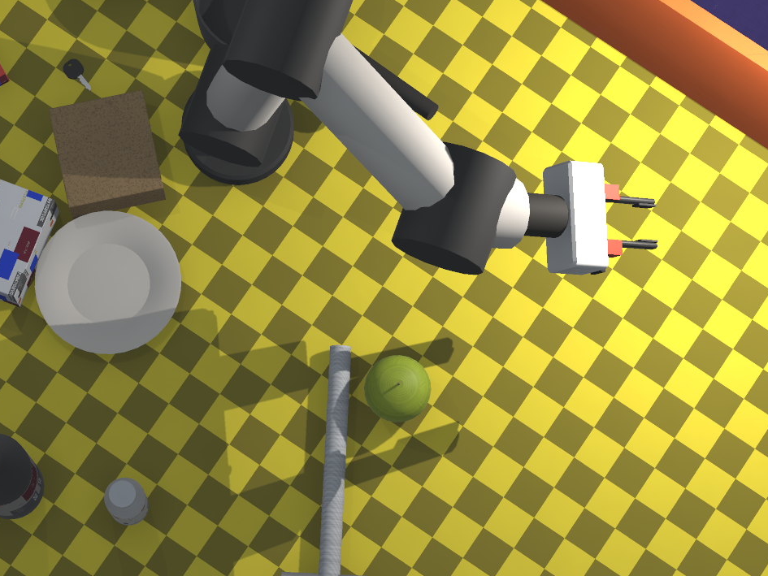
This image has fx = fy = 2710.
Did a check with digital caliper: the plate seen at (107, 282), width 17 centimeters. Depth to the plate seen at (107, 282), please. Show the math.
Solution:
Real size ≈ 17.0 cm (given)
Edges: (35, 282), (180, 282)
Size in pixels = 180 - 35 = 145 px
Depth = focal length * real size / size in pixels = 2710 * 17.0 / 145 = 317.7 cm
